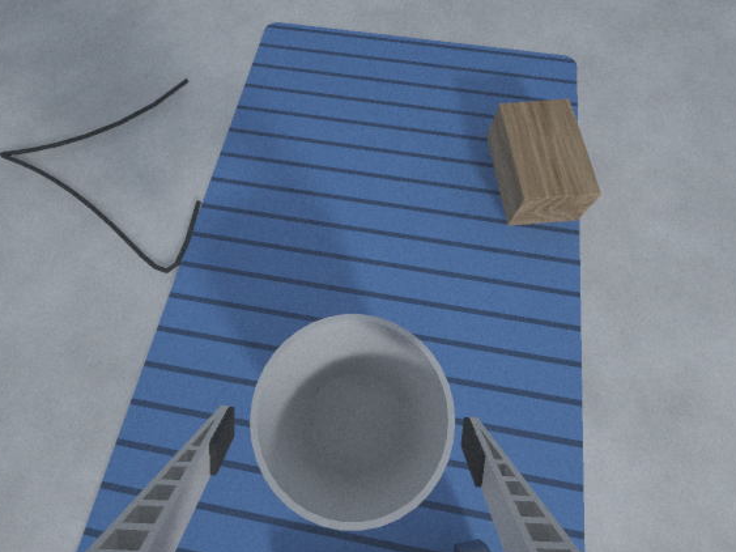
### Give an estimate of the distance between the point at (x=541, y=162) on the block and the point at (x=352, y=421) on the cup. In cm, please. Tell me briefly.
Close to 21cm.

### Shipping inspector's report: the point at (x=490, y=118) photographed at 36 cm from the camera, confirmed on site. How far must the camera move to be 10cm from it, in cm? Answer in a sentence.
It works out to 26cm.

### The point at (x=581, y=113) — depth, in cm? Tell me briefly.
36.5cm.

